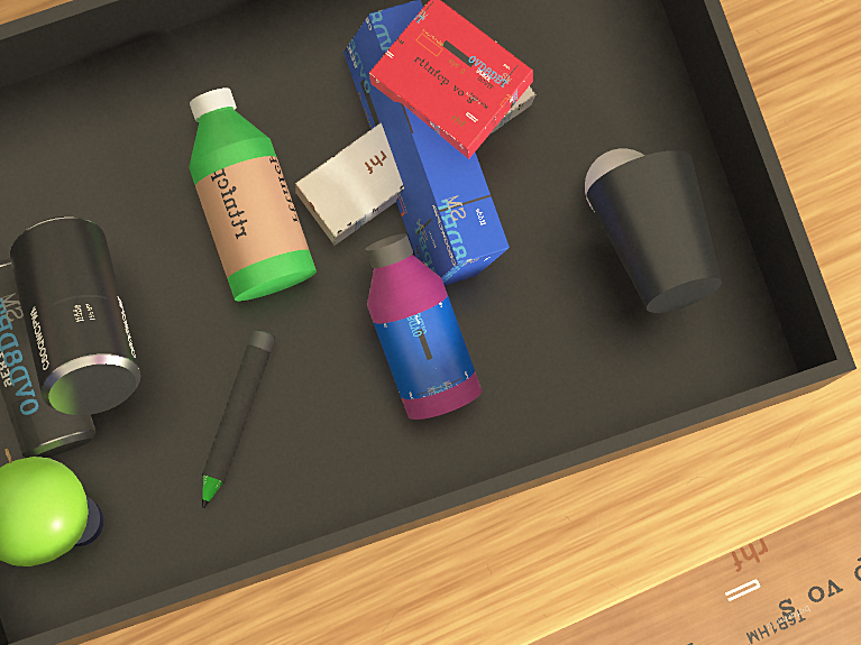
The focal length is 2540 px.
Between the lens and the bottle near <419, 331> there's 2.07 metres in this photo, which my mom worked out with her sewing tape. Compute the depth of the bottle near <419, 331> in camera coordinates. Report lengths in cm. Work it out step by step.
Depth = 207.0 cm (given)
Answer: 207.0 cm
